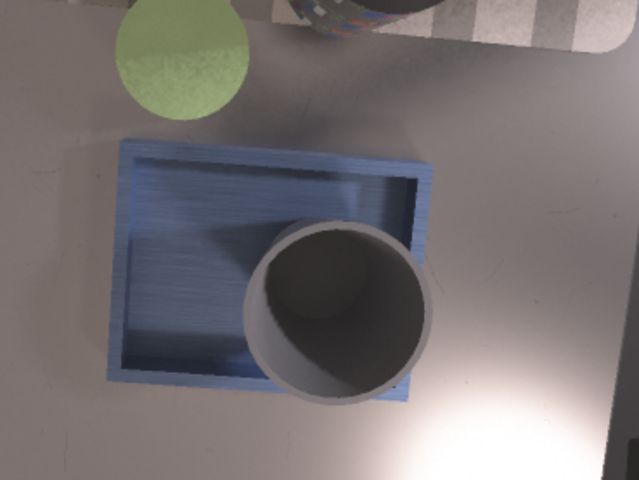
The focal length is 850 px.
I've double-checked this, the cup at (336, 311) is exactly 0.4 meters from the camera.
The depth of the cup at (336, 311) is 0.4 meters.
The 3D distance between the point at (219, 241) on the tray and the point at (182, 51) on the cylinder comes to 0.09 meters.
